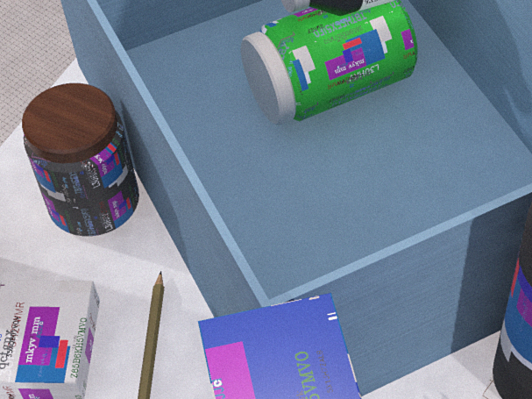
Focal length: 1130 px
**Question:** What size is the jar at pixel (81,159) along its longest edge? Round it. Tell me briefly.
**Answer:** My estimate is 12 cm.

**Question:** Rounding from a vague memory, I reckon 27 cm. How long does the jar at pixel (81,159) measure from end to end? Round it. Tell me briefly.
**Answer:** close to 12 cm

